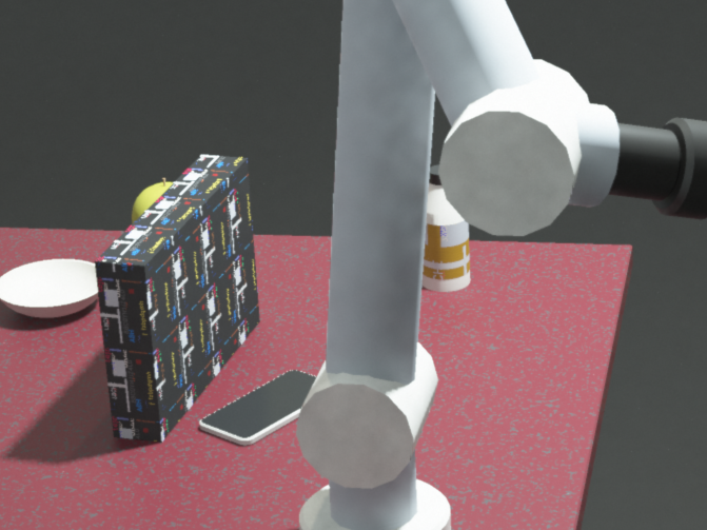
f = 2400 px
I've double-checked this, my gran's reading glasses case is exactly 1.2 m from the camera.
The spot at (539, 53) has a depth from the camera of 5.88 m.
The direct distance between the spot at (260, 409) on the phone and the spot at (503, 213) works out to 0.66 m.
